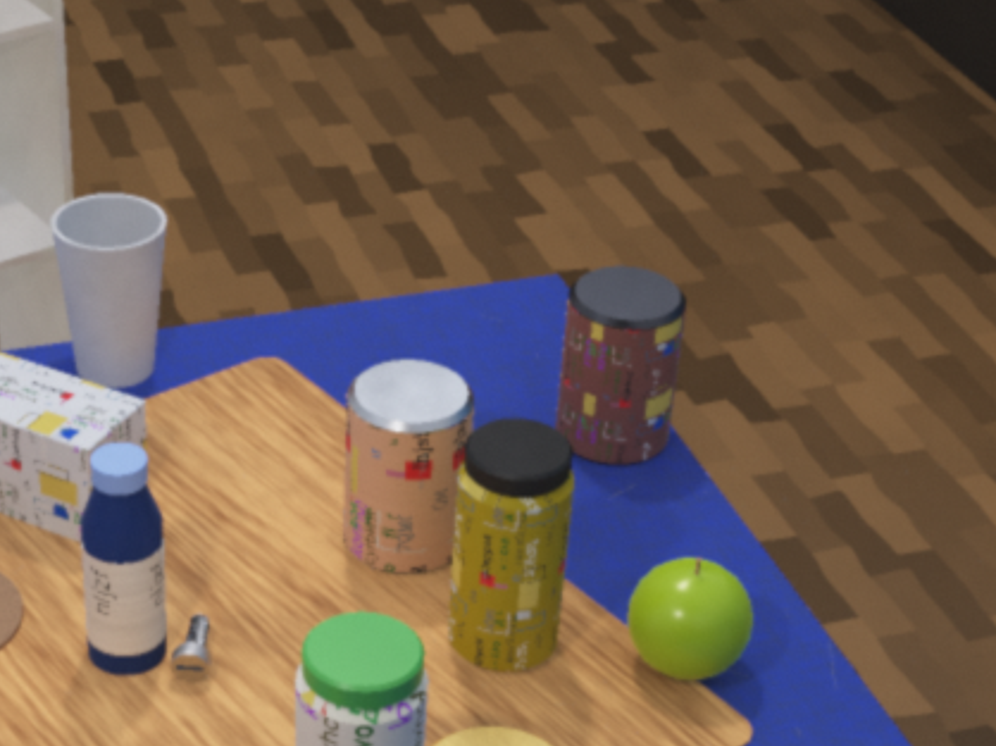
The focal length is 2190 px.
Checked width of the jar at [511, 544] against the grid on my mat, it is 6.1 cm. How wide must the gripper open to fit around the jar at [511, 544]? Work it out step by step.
Actual span ≈ 6.1 cm (as stated)
No estimate is needed, so the answer is 6.1 cm.
